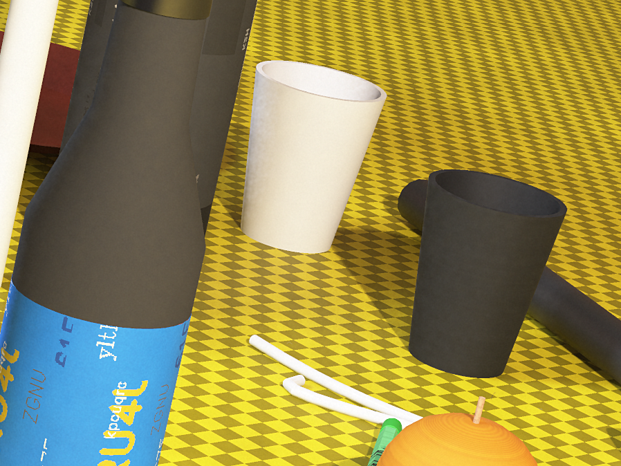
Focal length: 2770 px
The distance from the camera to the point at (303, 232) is 1411 millimeters.
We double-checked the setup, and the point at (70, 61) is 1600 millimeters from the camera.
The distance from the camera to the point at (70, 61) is 1600 millimeters.
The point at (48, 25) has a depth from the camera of 1194 millimeters.
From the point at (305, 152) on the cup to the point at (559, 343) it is 156 millimeters.
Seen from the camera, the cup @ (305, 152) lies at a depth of 1364 millimeters.
